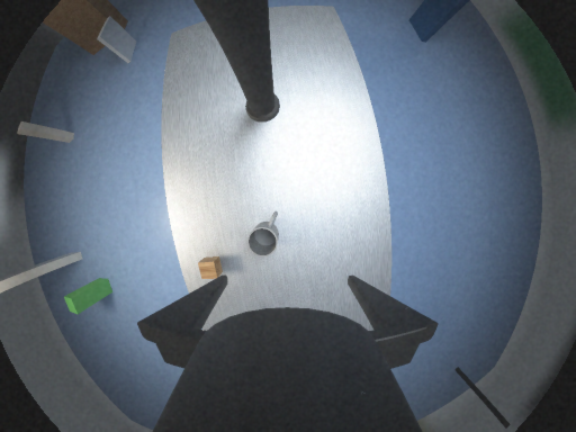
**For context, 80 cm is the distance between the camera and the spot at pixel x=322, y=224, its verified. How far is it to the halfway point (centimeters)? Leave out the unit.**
40

